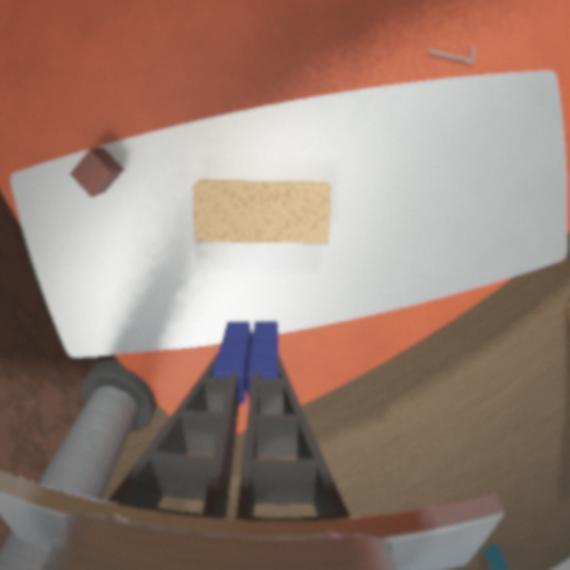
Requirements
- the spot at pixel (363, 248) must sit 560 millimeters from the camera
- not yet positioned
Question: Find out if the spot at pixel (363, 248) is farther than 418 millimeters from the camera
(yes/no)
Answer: no

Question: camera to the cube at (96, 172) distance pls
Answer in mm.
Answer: 292

